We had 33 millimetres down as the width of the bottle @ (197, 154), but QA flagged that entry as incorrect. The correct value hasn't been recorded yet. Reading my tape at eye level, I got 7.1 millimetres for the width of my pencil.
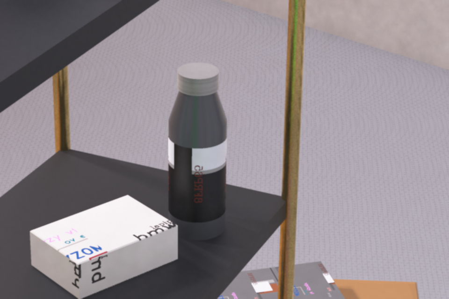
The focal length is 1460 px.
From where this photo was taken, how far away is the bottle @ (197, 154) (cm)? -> 105.1
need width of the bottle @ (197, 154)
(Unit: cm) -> 4.2
